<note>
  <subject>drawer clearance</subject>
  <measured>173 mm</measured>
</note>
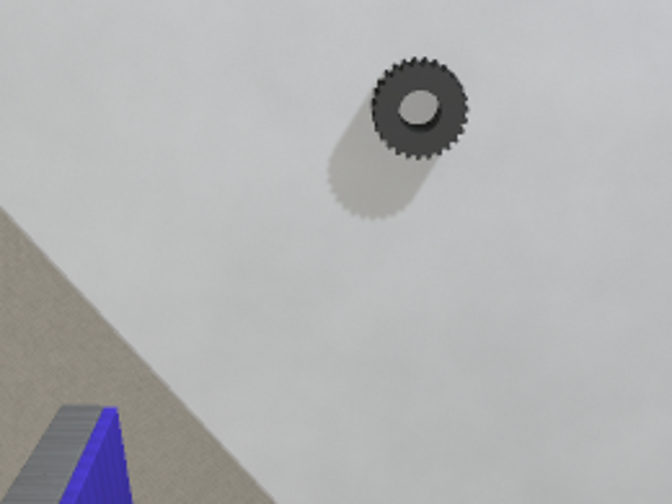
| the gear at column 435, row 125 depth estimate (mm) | 318 |
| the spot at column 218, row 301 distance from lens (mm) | 353 |
